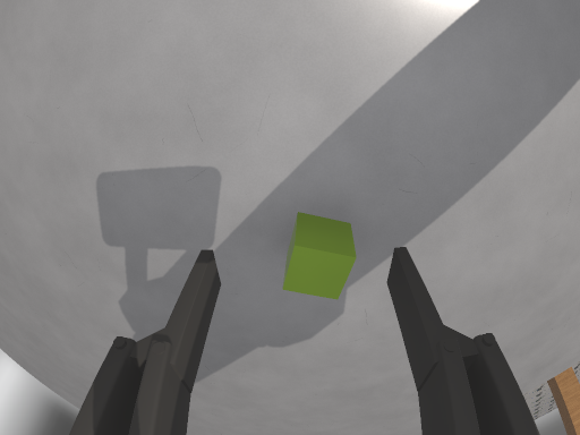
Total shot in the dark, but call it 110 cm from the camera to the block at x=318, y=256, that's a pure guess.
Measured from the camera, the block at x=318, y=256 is 12.4 cm away.
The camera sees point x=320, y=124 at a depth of 12.2 cm.
